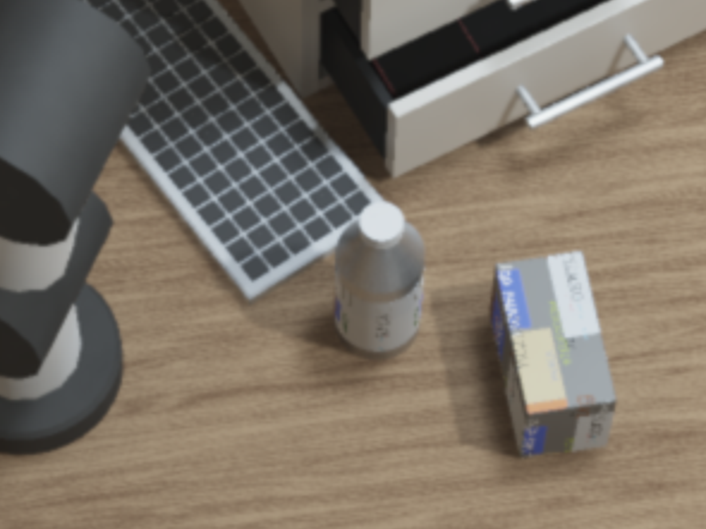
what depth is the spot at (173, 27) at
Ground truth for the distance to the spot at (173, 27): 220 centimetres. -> According to the information above, 220 centimetres.
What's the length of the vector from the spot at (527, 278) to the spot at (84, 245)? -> I get 33 centimetres.
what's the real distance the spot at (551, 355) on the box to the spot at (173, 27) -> 42 centimetres
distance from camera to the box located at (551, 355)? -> The depth is 200 centimetres.
